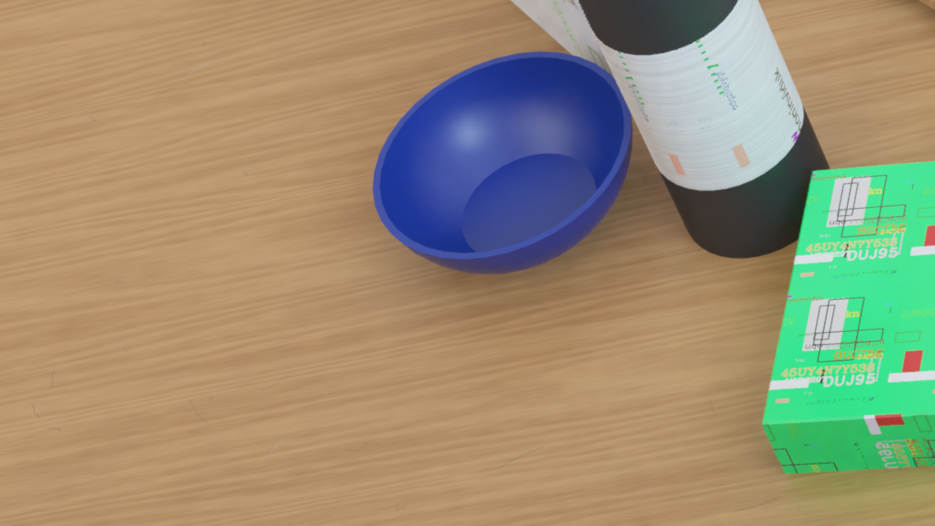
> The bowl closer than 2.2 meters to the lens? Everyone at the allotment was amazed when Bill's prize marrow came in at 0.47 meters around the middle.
yes
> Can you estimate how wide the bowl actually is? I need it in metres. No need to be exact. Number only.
0.1
